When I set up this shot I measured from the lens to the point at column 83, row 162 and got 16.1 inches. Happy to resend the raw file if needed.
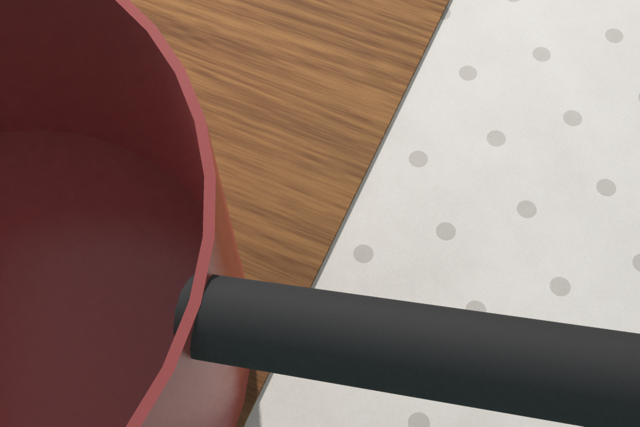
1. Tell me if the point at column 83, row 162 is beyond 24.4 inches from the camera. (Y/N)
N
